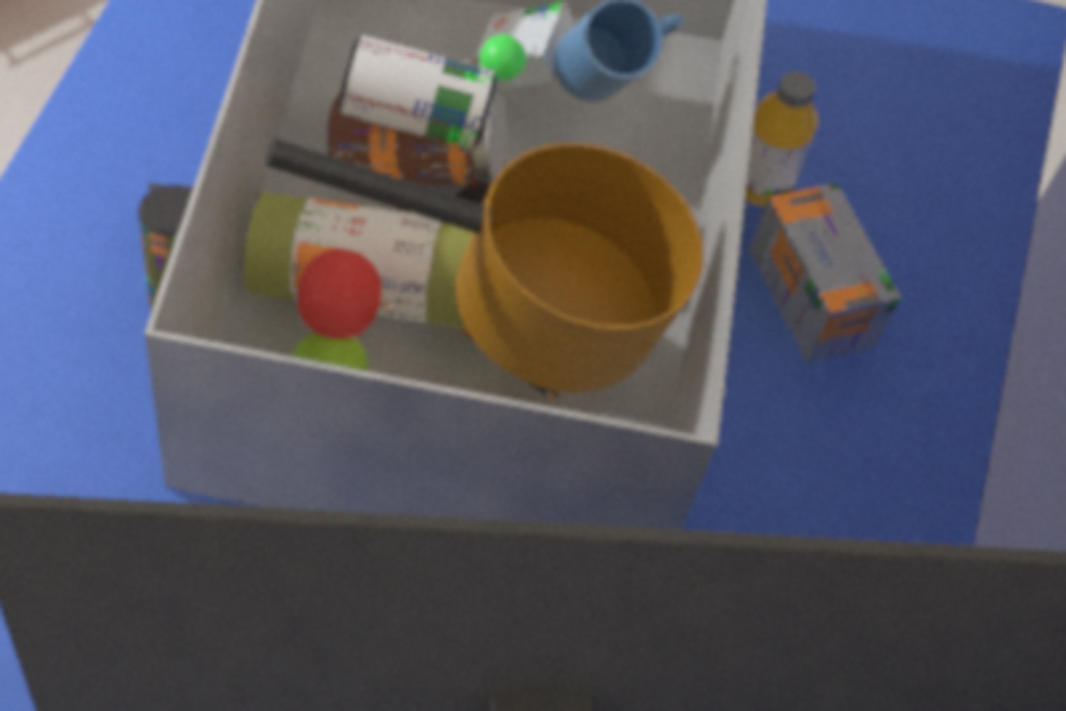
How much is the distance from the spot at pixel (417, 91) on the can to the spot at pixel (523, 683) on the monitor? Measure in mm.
My estimate is 577mm.
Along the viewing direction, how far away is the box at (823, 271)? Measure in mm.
It's about 1391mm away.
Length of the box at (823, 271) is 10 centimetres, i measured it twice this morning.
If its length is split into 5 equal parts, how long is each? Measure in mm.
Going by the figure you gave, it's 20mm.
